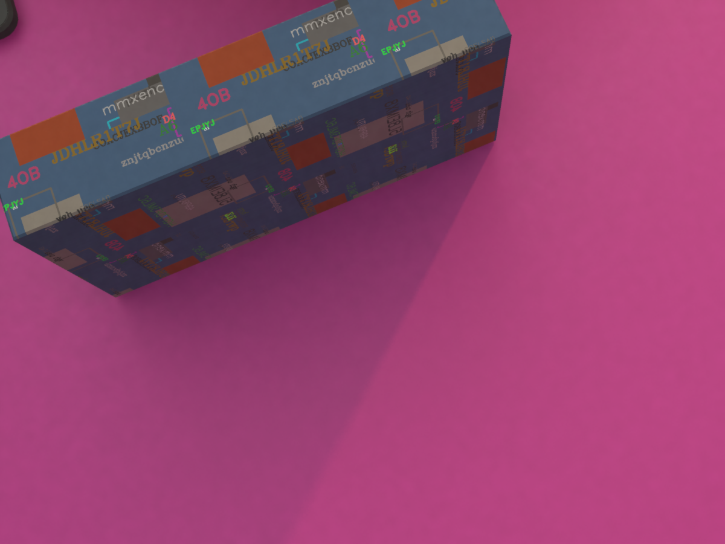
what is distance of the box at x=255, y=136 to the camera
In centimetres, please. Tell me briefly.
About 30.2 centimeters.
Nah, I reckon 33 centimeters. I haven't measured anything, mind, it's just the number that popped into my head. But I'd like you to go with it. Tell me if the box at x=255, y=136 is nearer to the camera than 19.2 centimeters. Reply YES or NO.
NO
